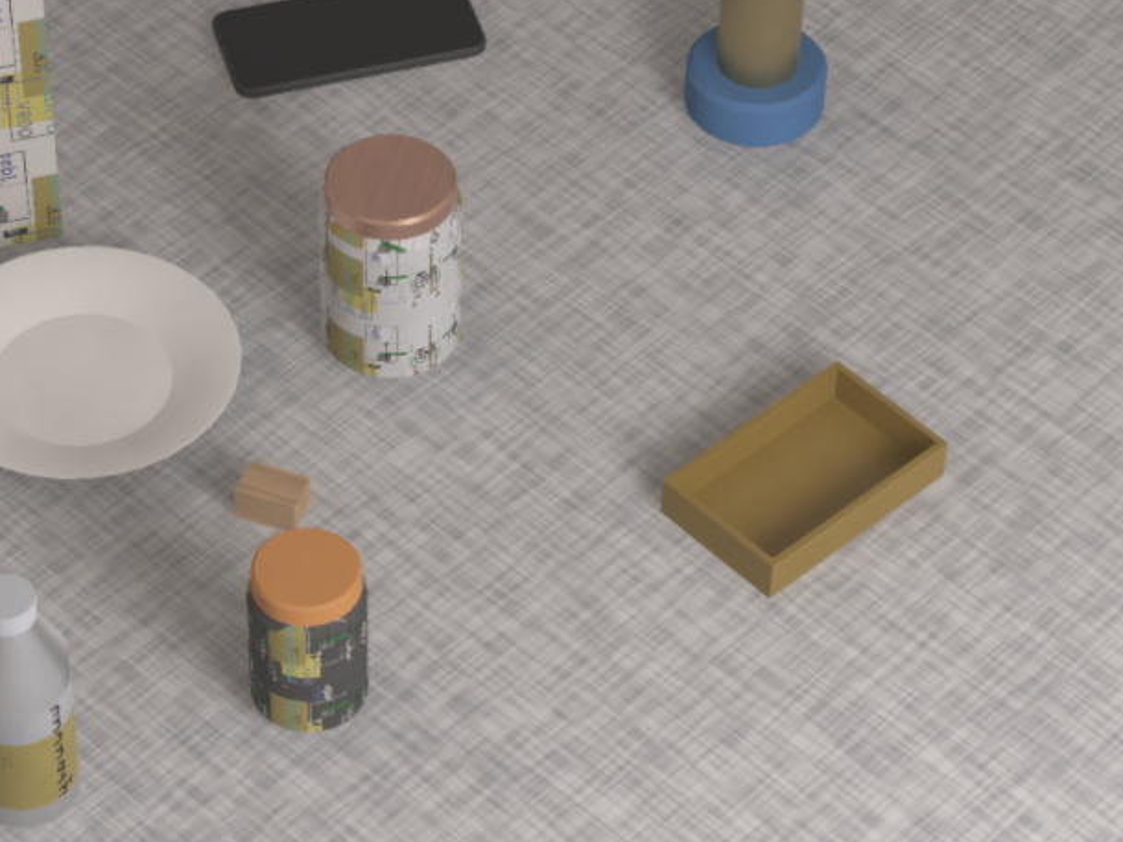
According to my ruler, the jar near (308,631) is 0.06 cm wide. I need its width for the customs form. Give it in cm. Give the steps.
0.06 cm can't be right, so I'll go by the picture.
Depth ≈ 215.0 cm
Edges: (248, 630), (367, 630)
Apparent span = 367 − 248 = 119 px
Focal length ≈ 4170 px
Real span = depth × apparent span / focal length = 215.0 × 119 / 4170 = 6.1 cm
